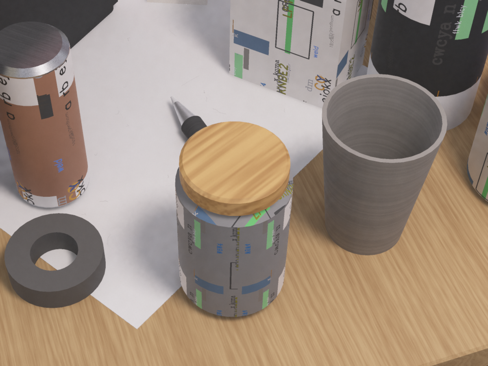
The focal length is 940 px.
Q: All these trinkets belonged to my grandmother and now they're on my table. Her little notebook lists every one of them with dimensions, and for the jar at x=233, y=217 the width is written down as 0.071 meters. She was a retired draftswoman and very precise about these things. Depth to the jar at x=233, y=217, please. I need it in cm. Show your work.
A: True span = 7.1 cm (from the question)
Endpoints: (177, 218), (289, 218)
Apparent span = 289 - 177 = 112 px
Distance = focal length * true span / apparent span = 940 * 7.1 / 112 = 59.6 cm
